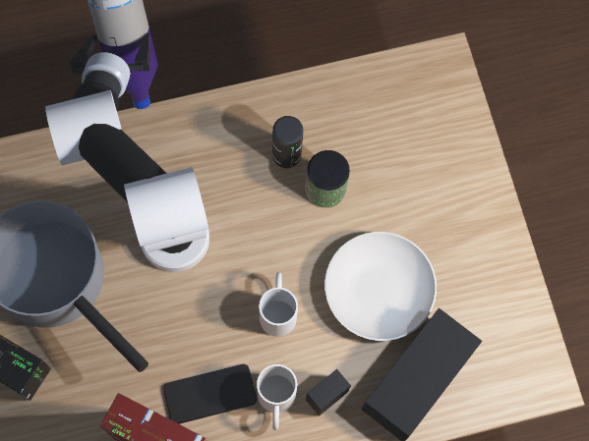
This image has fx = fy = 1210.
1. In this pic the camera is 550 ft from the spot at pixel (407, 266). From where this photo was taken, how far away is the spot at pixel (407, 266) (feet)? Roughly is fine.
It looks closer to 7 ft, so I'd double-check that 550 ft.
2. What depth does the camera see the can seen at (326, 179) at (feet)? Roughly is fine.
The depth is 7 ft.
